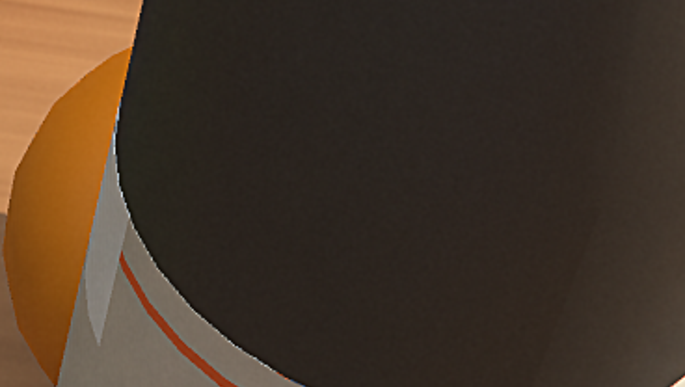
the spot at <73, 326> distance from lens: 37.5 cm
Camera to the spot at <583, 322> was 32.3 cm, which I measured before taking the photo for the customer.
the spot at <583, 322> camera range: 32.3 cm
